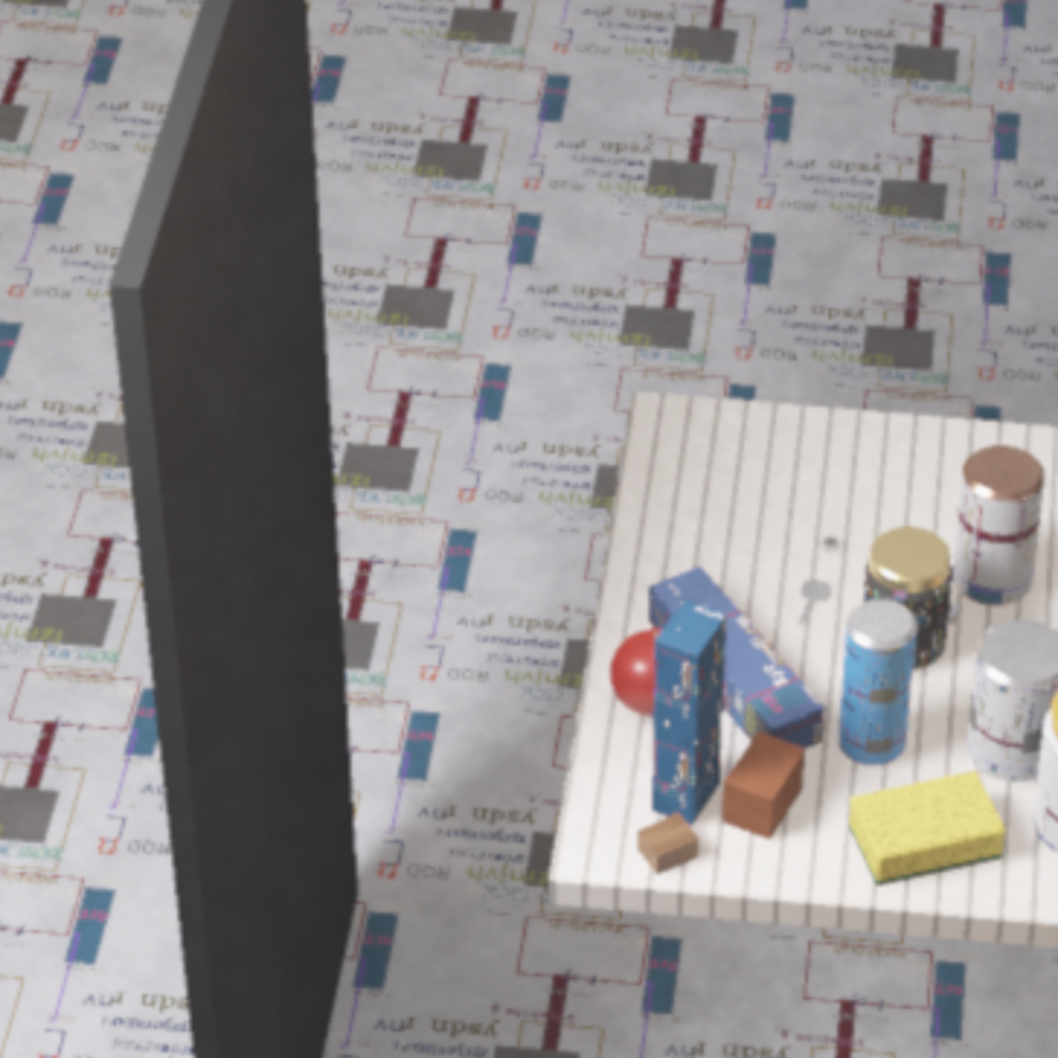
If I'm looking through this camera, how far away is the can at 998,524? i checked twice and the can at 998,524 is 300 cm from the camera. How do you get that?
Depth: about 300.0 cm (as stated)
Answer: 300.0 cm
